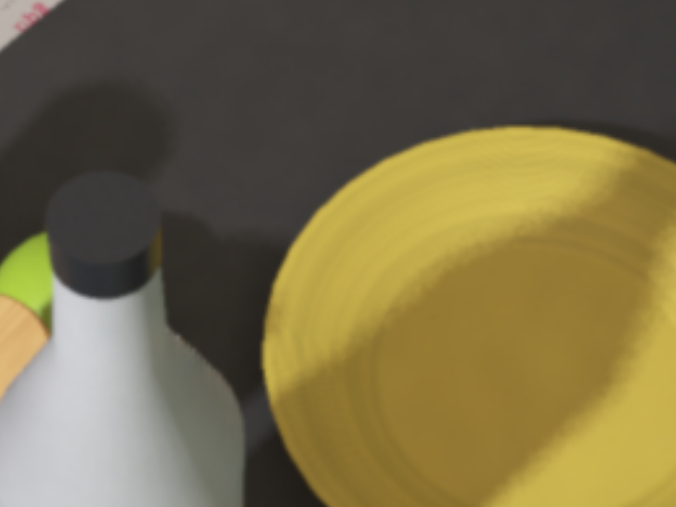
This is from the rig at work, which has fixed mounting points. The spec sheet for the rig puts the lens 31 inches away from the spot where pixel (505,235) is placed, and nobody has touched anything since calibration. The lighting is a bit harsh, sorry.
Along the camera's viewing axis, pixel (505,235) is 31 inches out.
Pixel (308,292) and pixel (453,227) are 2 inches apart.
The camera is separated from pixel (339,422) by 29 inches.
